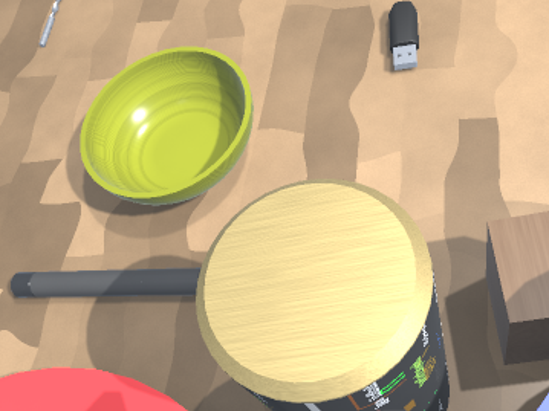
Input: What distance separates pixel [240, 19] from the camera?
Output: 41 centimeters
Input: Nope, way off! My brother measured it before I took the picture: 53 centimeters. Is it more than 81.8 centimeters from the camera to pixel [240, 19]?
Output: nope
